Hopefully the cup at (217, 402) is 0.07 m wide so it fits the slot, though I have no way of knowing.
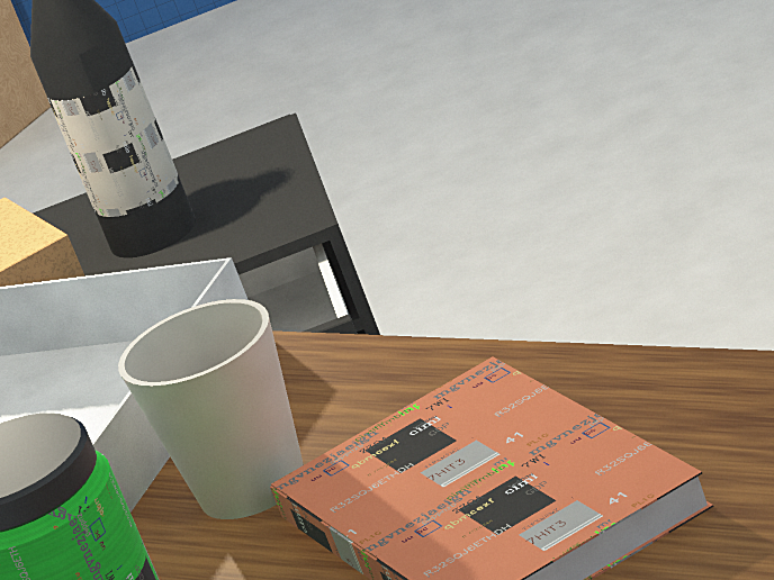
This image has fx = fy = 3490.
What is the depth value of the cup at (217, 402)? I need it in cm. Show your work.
Real span ~ 6.3 cm
Opposite edges: (161, 441), (283, 380)
Span in the image = sqrt((283 - 161)**2 + (441 - 380)**2) = 136 px
Distance = focal length * real span / span in the image = 3490 * 6.3 / 136 = 161.7 cm
